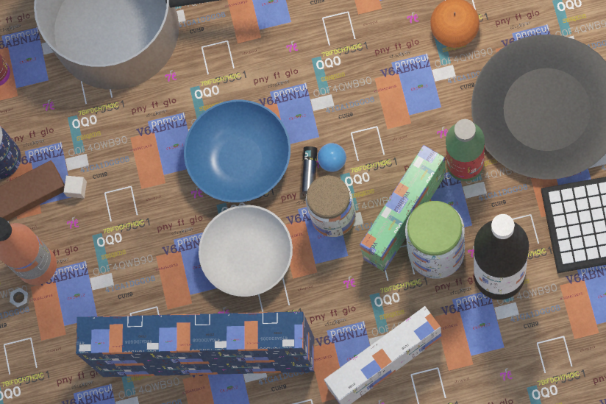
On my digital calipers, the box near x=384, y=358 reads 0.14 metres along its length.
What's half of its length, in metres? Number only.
0.07
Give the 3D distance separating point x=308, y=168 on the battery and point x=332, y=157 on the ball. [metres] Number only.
0.03
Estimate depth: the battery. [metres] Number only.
2.13
